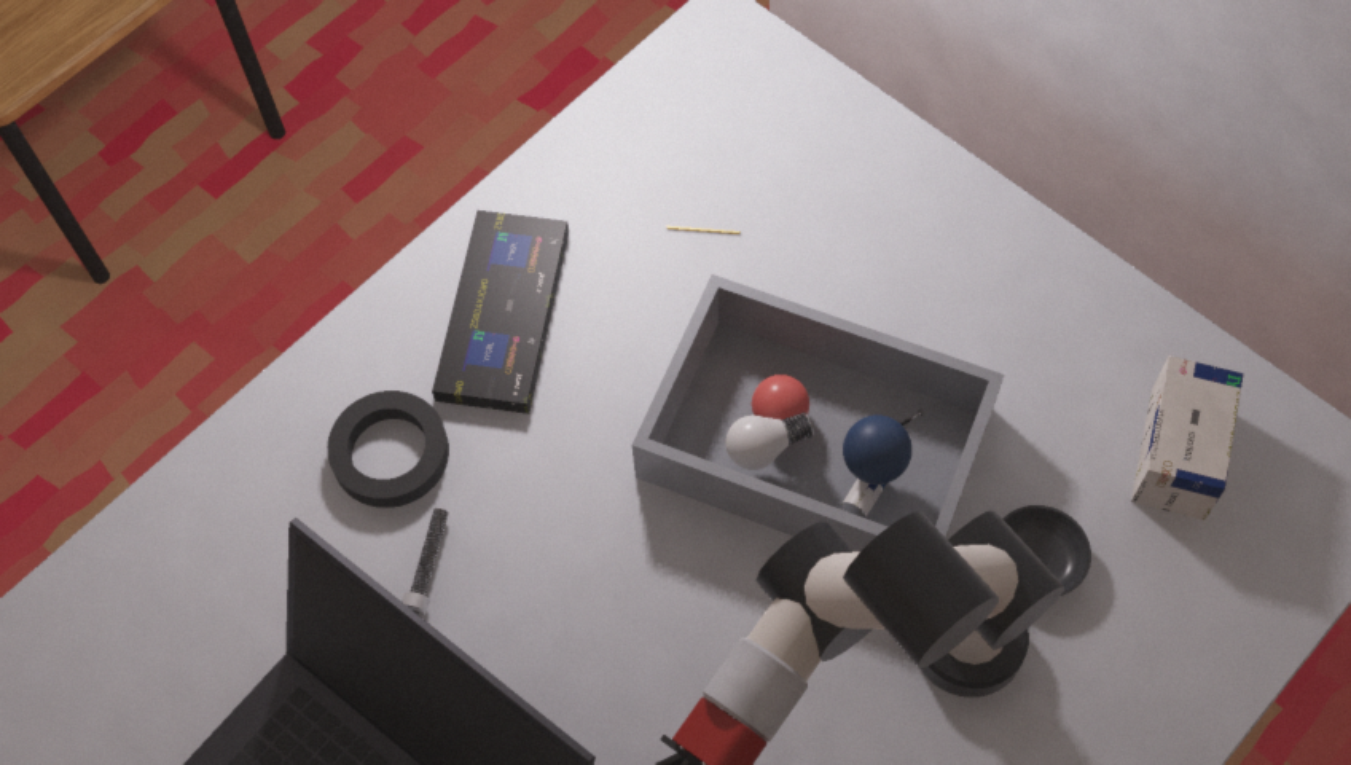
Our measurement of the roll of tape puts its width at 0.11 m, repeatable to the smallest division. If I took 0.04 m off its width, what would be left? 0.07 m
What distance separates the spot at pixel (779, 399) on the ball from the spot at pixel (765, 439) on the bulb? 0.05 m
